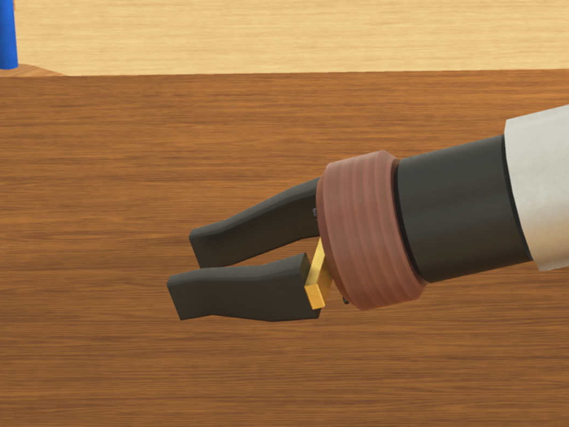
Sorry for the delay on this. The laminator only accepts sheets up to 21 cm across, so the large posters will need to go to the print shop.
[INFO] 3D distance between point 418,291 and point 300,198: 7.9 cm
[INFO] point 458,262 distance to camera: 73.8 cm
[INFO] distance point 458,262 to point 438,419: 30 cm
